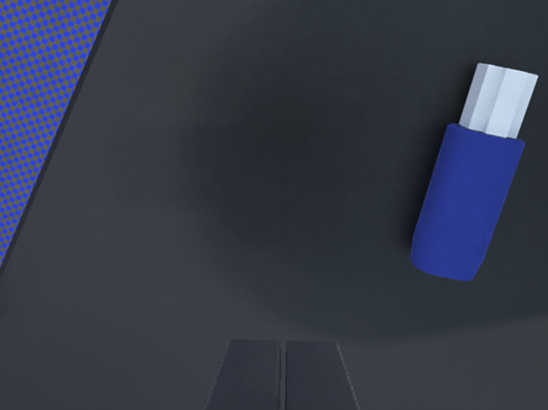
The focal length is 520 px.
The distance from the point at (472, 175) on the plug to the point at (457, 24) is 36 mm.
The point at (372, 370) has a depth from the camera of 152 mm.
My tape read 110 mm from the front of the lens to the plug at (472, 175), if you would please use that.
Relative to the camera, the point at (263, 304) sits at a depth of 134 mm.
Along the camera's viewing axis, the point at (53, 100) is 718 mm out.
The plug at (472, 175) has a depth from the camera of 110 mm.
